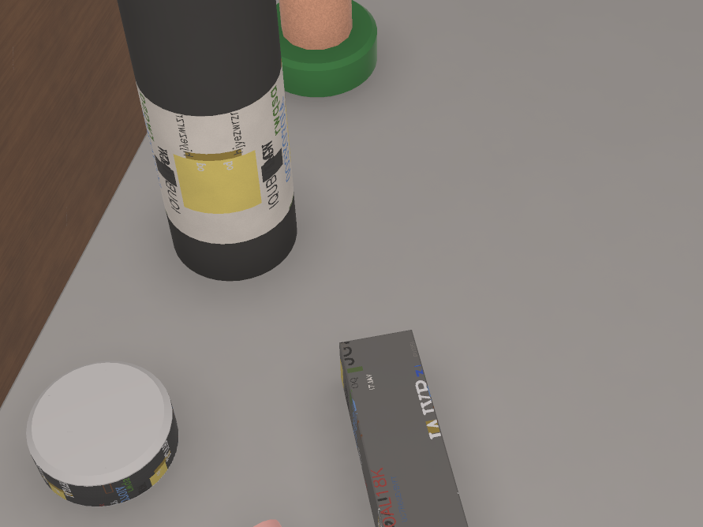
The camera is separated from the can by 64.2 cm.
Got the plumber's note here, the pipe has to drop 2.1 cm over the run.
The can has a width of 8.3 cm.
